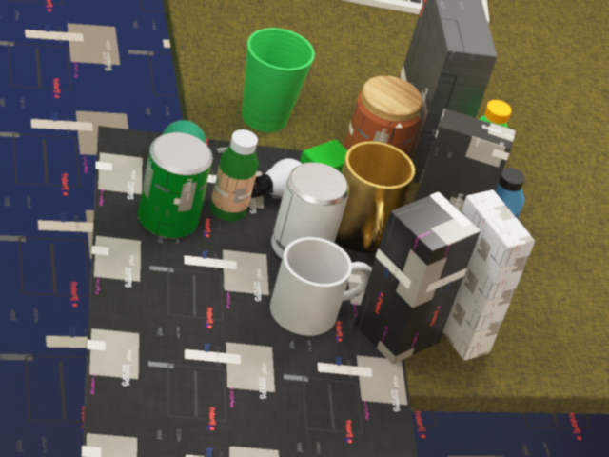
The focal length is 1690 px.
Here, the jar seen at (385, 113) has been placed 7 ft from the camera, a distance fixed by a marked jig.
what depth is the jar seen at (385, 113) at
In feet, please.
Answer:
7
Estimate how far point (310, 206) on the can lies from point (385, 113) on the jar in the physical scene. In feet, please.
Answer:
0.7
